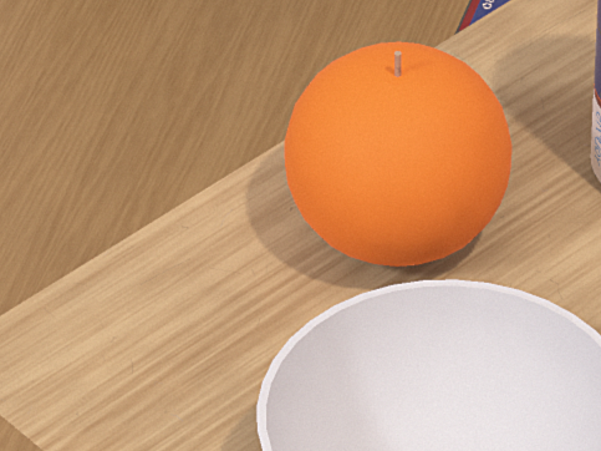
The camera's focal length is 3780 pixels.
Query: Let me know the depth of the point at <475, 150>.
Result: 1.35 metres
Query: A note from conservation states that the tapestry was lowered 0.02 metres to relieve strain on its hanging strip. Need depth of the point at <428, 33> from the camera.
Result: 2.86 metres
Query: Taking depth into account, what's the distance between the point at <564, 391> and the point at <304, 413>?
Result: 0.09 metres
